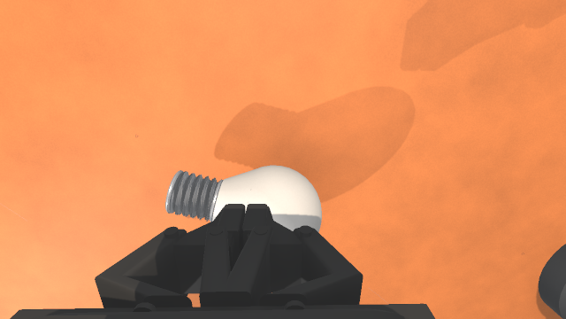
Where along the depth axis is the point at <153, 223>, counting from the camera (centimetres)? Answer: Approximately 18.9cm
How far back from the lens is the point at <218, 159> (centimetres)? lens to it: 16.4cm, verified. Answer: 16.4cm
